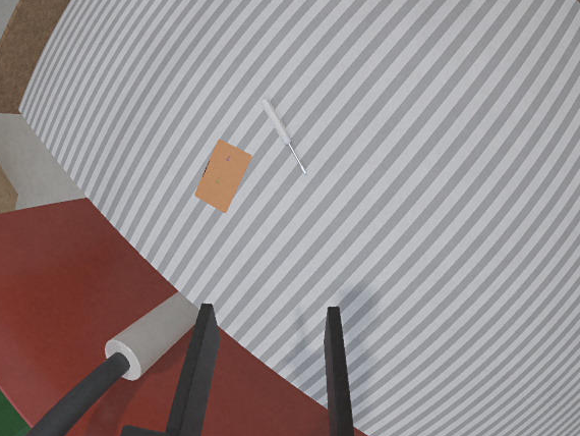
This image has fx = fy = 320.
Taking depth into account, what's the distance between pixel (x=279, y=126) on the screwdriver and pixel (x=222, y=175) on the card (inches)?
From pixel (x=279, y=126) on the screwdriver to pixel (x=222, y=175) on the card it is 4 inches.

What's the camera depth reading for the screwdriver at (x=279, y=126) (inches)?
The range from the camera to the screwdriver at (x=279, y=126) is 14.9 inches.

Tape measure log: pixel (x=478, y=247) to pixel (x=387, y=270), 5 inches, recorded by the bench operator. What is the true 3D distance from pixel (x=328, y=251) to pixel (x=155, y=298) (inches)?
Going straight from pixel (x=328, y=251) to pixel (x=155, y=298) covers 26.1 inches.

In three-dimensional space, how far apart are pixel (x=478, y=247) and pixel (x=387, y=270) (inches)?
In the real scene, pixel (x=478, y=247) and pixel (x=387, y=270) are separated by 5 inches, point to point.

